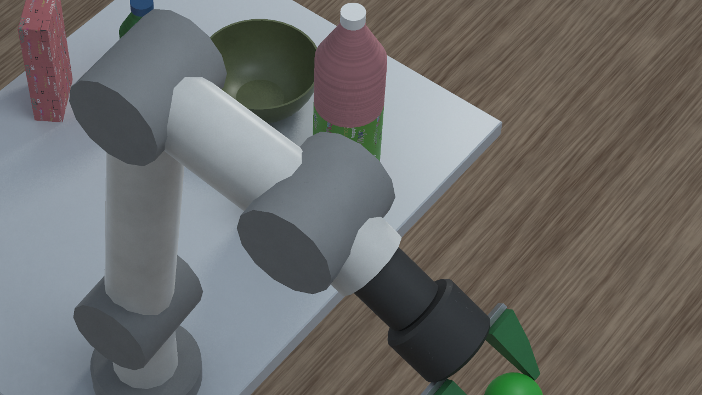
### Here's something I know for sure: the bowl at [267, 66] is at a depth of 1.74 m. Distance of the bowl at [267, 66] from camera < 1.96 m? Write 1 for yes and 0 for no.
1

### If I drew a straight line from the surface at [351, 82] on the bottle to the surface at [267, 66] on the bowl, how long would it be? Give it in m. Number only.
0.27

